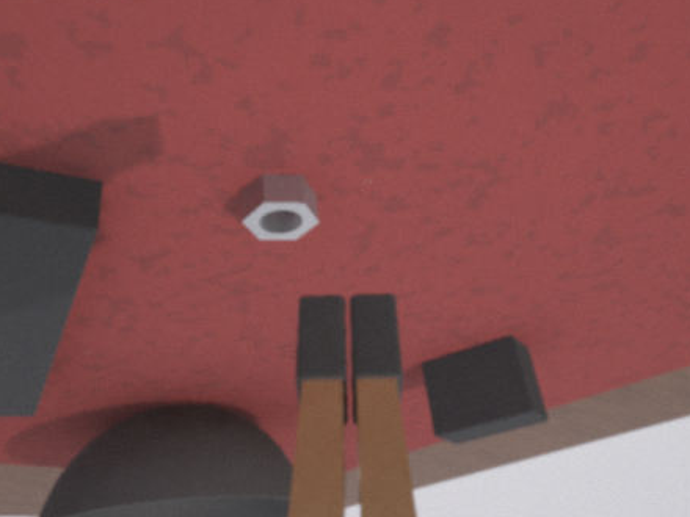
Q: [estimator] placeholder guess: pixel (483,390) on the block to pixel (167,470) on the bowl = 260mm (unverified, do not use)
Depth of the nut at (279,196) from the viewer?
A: 231mm
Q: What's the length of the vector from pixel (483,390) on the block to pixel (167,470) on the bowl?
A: 205mm
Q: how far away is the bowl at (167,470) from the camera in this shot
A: 393mm
